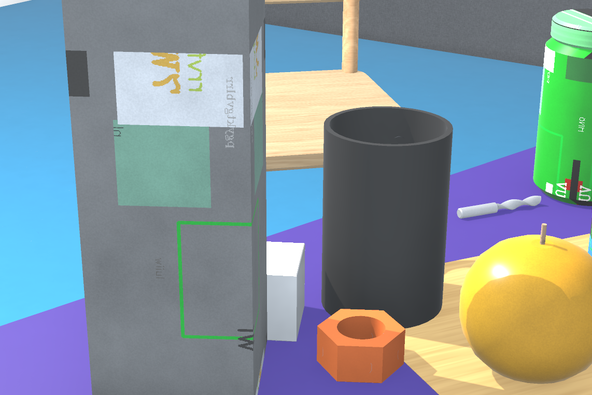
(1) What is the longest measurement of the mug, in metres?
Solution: 0.115 m.
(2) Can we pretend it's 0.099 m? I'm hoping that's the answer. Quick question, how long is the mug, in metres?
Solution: I'd put the mug at 0.115 m.
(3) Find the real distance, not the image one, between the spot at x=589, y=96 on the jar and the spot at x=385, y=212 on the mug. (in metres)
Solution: It comes to 0.231 m.
